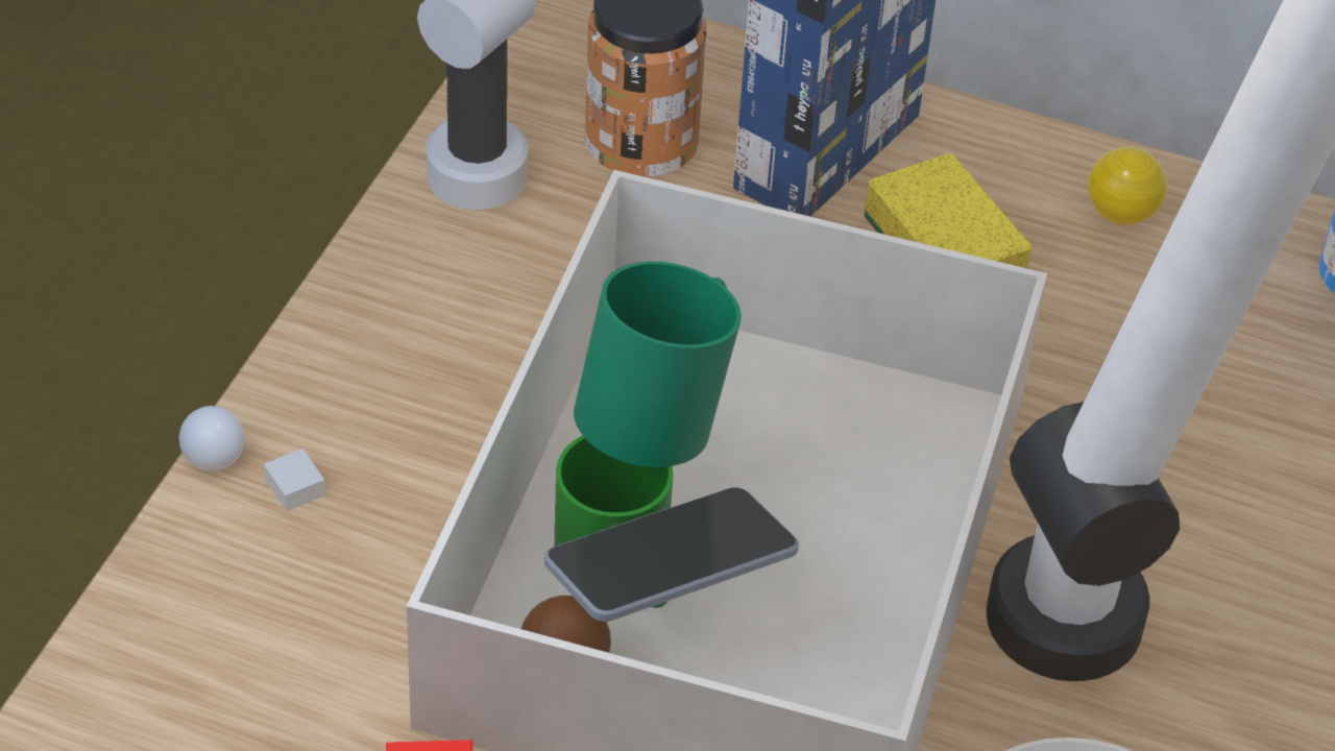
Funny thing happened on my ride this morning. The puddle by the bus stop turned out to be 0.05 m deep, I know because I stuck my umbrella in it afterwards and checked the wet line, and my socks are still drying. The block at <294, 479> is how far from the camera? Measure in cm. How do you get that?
True span ≈ 3.3 cm
Endpoints: (271, 489), (317, 470)
Span in pixels = sqrt((317 - 271)^2 + (489 - 470)^2) = 50 px
Focal length ≈ 2840 px
Distance from the camera = focal length * true span / span in pixels = 2840 * 3.3 / 50 = 187.4 cm
